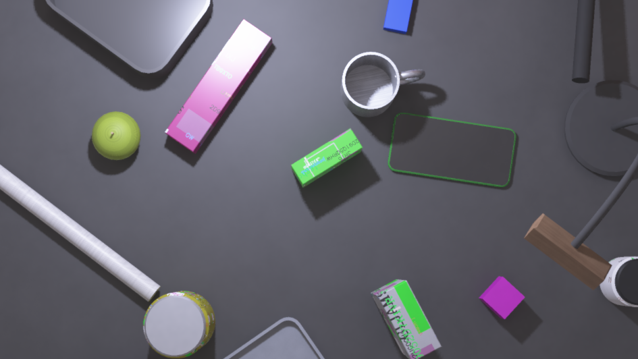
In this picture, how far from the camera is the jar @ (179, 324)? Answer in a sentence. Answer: The depth is 1.62 metres.
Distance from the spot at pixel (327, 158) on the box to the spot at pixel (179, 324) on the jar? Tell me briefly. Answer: Close to 0.28 metres.
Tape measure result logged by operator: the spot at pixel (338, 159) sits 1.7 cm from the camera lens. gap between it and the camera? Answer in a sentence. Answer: About 1.7 metres, going by the photo. Is 1.7 cm a typo?
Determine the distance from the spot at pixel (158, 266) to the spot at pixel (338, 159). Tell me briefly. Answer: Approximately 0.28 metres.
